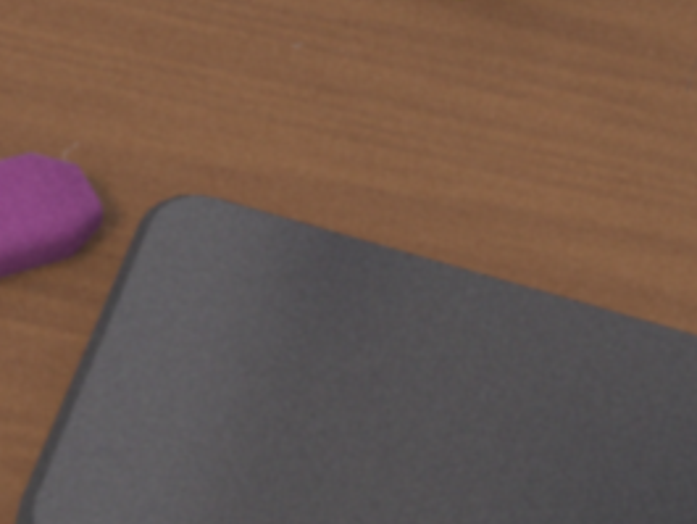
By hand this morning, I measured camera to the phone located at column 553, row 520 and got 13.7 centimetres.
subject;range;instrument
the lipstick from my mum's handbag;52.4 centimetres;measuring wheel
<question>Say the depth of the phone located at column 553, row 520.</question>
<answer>13.7 centimetres</answer>
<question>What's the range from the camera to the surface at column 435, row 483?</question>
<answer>13.7 centimetres</answer>
